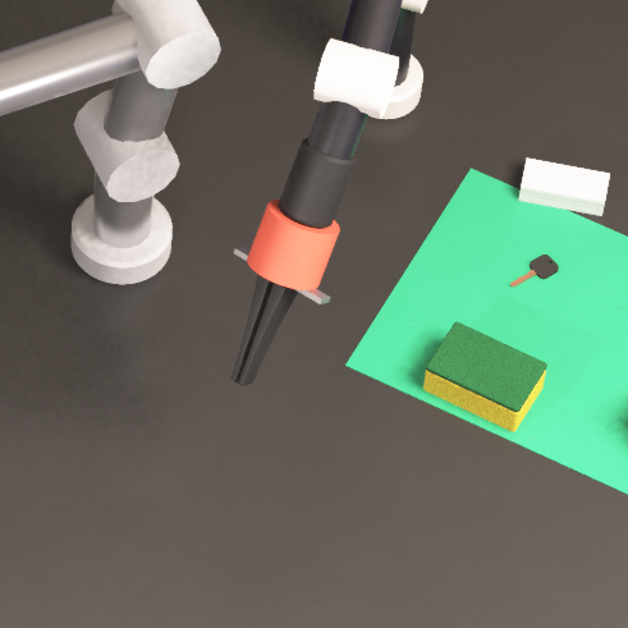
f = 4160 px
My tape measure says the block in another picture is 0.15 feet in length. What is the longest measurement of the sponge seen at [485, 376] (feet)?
0.3 feet
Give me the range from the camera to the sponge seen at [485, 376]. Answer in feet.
13 feet
